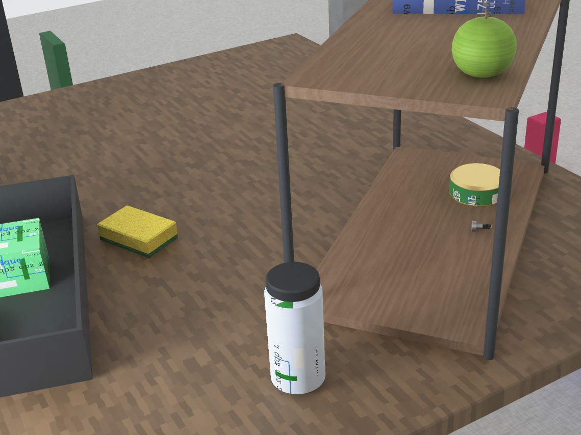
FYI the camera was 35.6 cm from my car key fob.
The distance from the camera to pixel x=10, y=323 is 108.6 cm.
